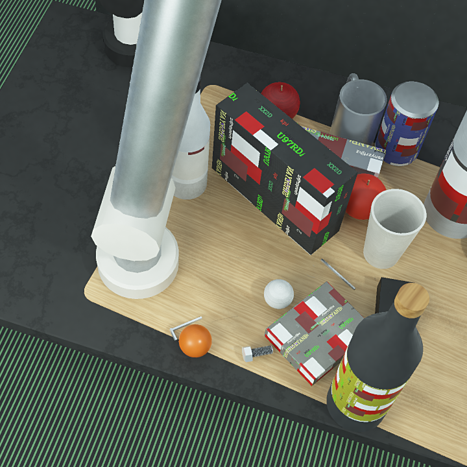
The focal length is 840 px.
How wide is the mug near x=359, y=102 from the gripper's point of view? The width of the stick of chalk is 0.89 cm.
6.6 cm

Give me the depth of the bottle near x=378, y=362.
88.5 cm

